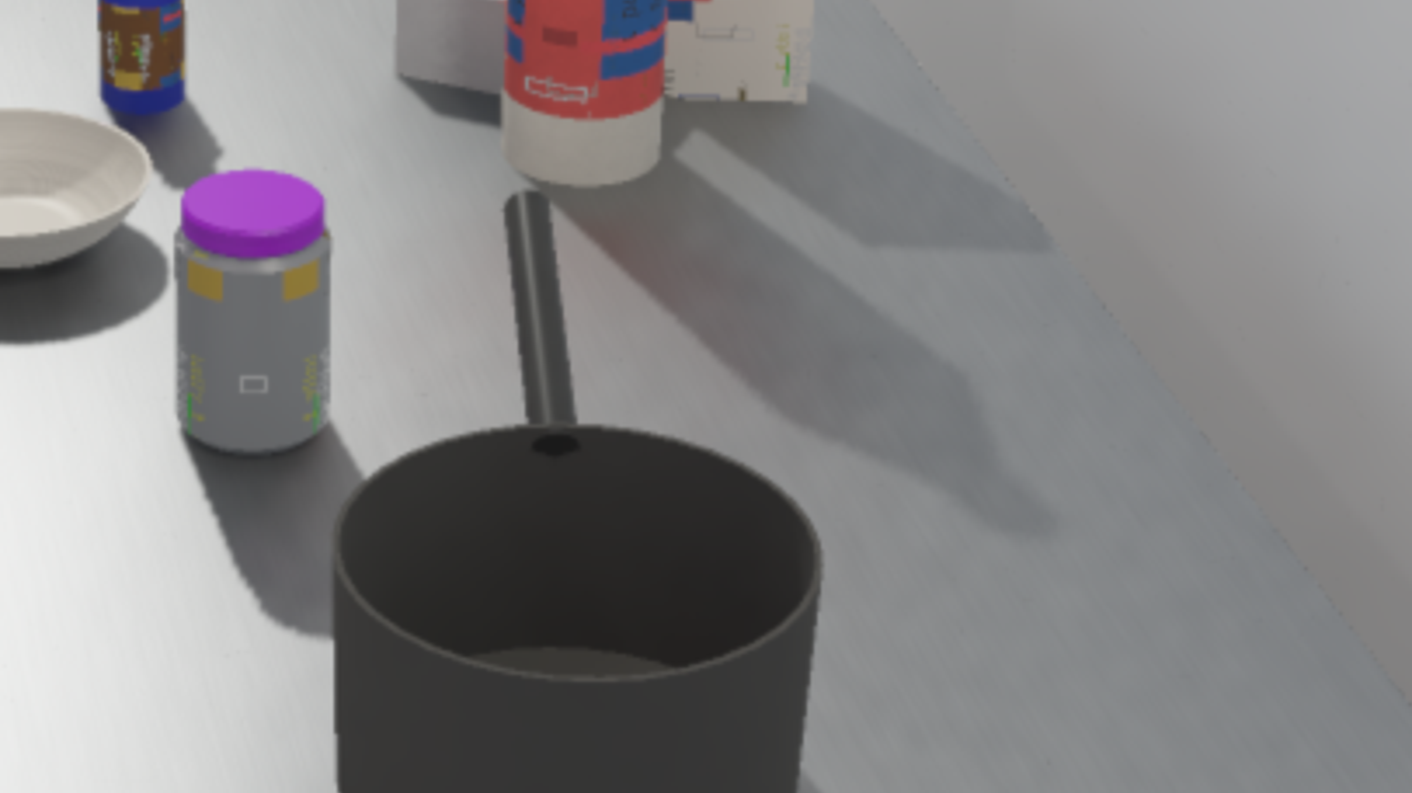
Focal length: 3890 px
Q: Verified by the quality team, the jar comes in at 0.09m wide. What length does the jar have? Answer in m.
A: 0.17m
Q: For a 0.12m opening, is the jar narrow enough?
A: Yes
